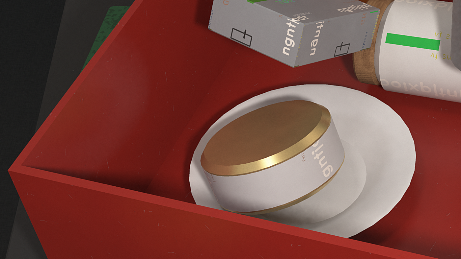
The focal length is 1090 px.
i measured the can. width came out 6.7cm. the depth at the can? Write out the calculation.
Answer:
True size: about 6.7 cm (as stated)
Opposite edges: (209, 183), (337, 132)
Apparent size = sqrt((337 - 209)^2 + (183 - 132)^2) = 138 px
Distance = focal length * true size / apparent size = 1090 * 6.7 / 138 = 52.9 cm
